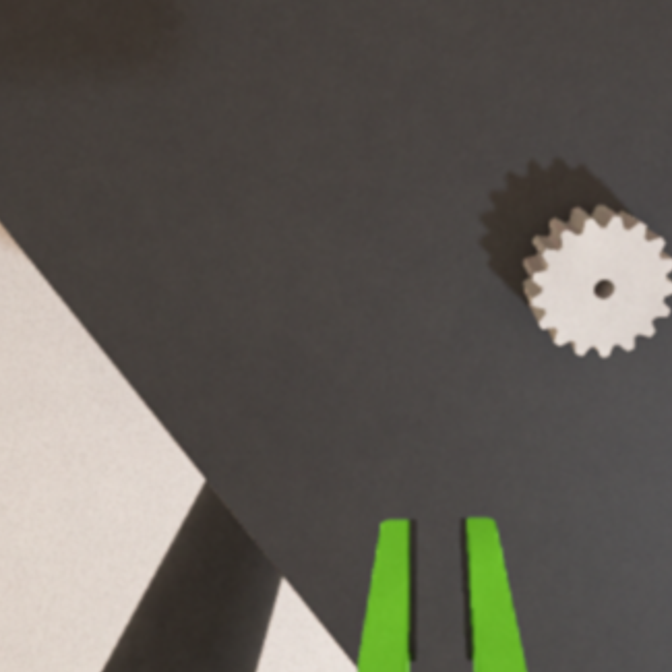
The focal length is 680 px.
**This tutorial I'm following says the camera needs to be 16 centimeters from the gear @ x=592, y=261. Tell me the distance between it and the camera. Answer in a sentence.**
It's 21.5 centimeters away.

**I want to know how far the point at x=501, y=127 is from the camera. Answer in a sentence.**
It's about 22.4 centimeters away.

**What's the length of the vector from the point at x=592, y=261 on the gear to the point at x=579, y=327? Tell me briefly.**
Close to 2.3 centimeters.

